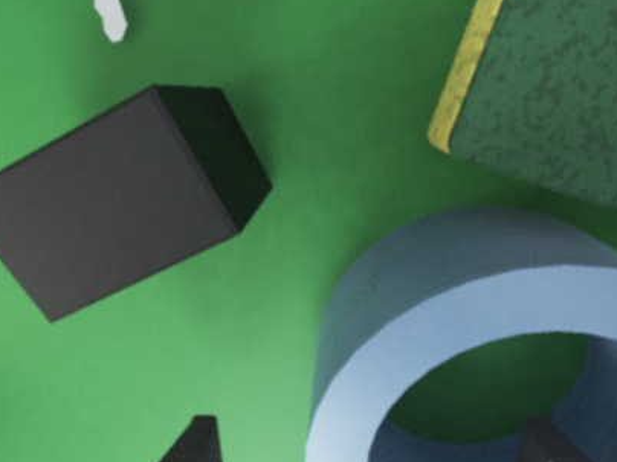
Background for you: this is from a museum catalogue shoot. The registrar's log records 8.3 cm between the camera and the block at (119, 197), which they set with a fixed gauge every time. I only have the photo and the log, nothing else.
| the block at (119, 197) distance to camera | 8.3 cm |
